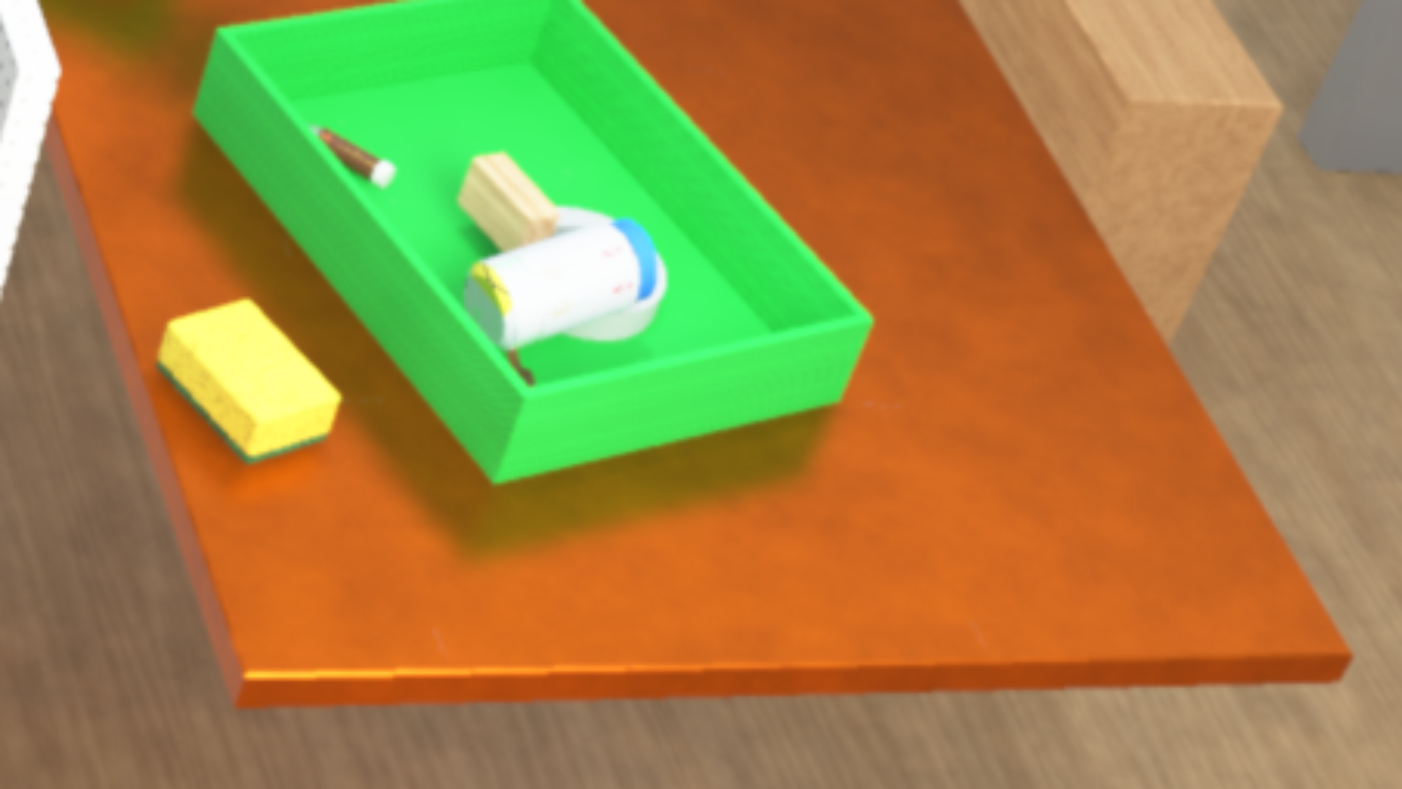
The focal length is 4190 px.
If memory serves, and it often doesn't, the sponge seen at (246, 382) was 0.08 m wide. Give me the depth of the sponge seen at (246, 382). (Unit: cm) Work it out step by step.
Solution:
Real size ~ 7.4 cm
Edge pixels: (205, 419), (287, 344)
Size in the image = sqrt((287 - 205)**2 + (419 - 344)**2) = 111 px
Distance from the camera = focal length * real size / size in the image = 4190 * 7.4 / 111 = 279.3 cm
